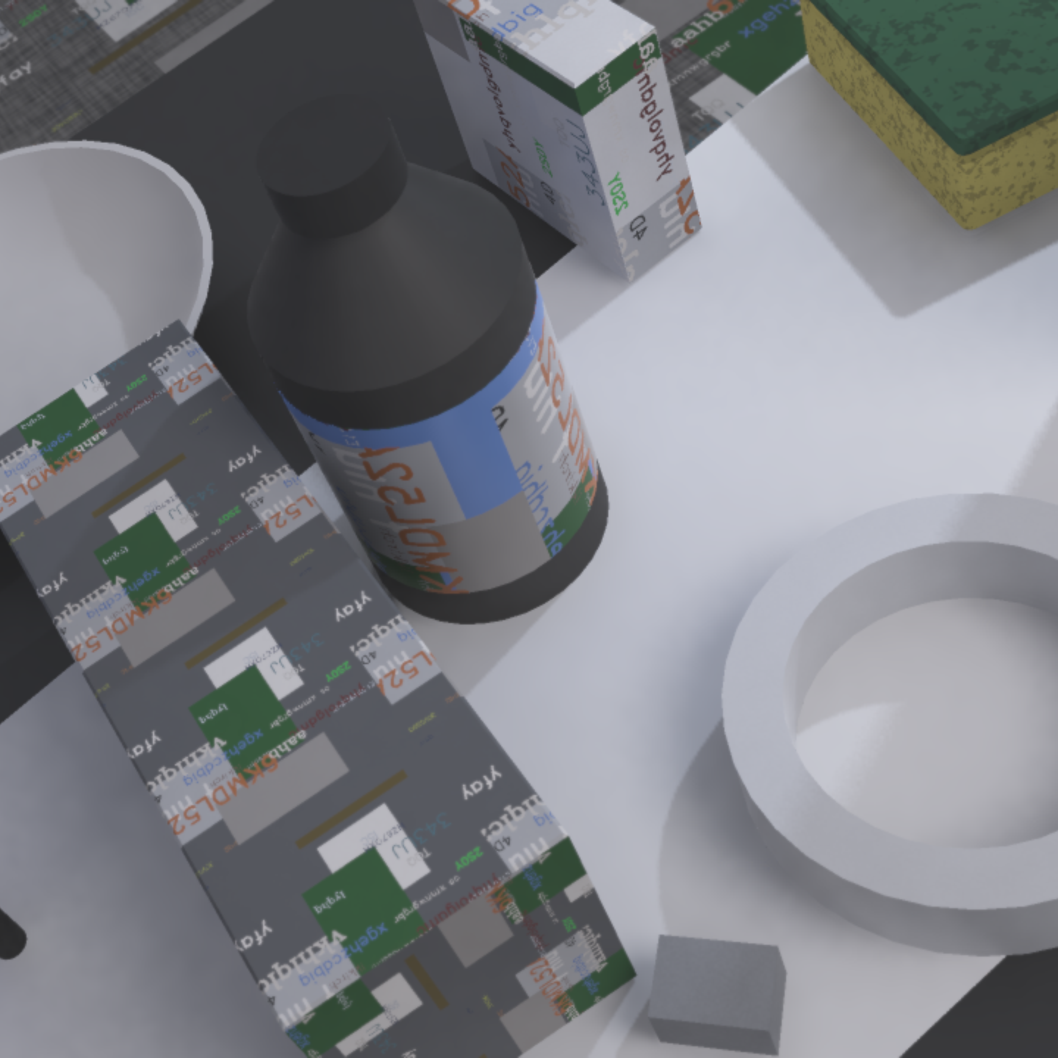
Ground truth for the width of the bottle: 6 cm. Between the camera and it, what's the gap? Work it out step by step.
Real size ≈ 6.0 cm, as given
Edges: (295, 418), (539, 295)
Size in the image = √((539 - 295)² + (418 - 295)²) = 273 px
Focal length ≈ 1860 px
Distance from the camera = focal length · real size / size in the image = 1860 · 6.0 / 273 = 40.9 cm
